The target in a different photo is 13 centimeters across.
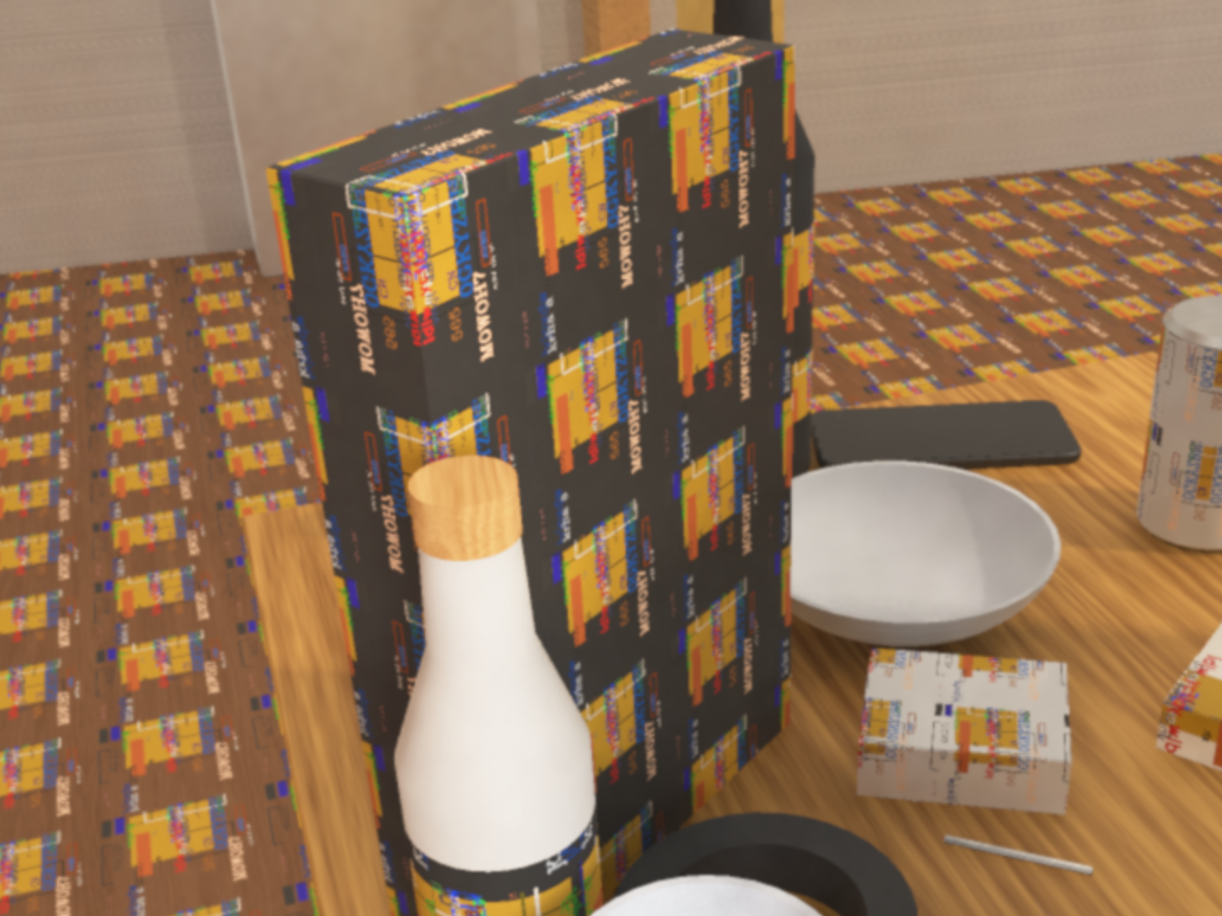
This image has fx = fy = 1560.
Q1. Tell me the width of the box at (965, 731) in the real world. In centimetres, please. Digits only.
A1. 8.6

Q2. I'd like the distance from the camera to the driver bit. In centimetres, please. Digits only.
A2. 62.8

